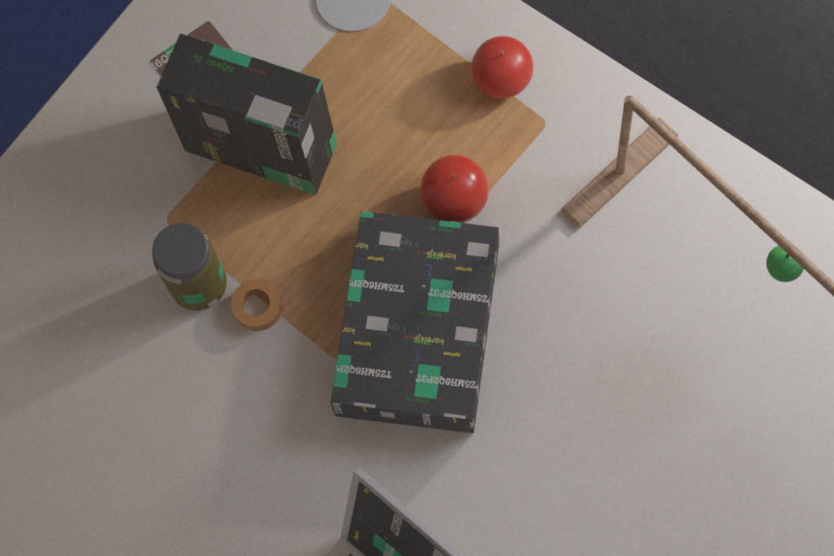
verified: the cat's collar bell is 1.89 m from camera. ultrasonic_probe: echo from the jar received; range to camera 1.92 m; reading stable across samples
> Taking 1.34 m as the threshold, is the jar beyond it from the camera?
yep
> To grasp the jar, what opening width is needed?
0.06 m
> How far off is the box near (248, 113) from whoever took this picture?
1.91 m
